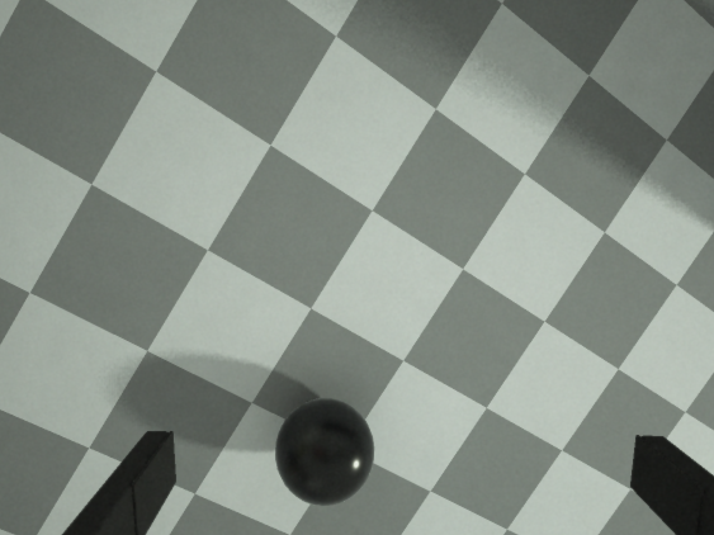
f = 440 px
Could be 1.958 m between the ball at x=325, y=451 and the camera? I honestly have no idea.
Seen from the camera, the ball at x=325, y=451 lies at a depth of 0.173 m.
